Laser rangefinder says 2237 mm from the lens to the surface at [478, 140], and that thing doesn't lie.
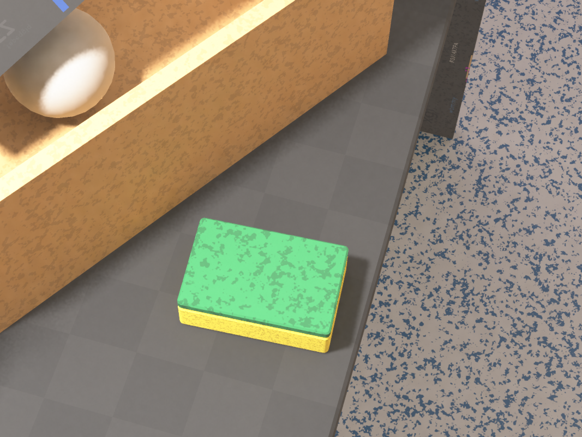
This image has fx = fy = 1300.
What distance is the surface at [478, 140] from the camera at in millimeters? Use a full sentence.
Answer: The surface at [478, 140] has a depth from the camera of 2237 mm.
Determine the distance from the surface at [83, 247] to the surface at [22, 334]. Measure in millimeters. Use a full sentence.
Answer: Between the surface at [83, 247] and the surface at [22, 334], the distance is 72 mm.
